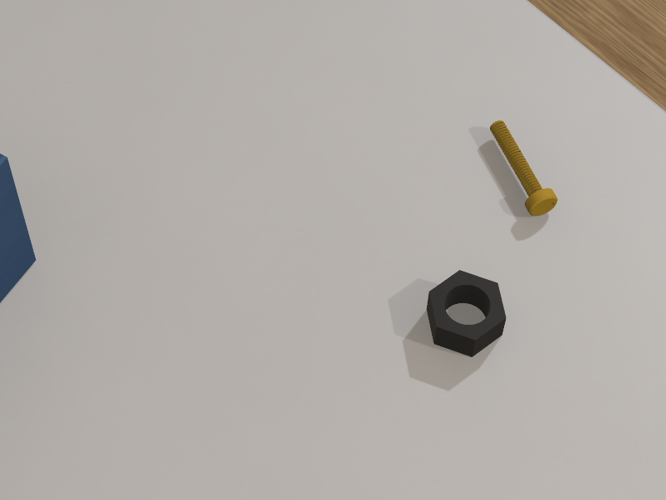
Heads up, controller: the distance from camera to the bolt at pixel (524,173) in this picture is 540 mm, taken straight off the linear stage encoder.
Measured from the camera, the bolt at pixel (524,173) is 540 mm away.
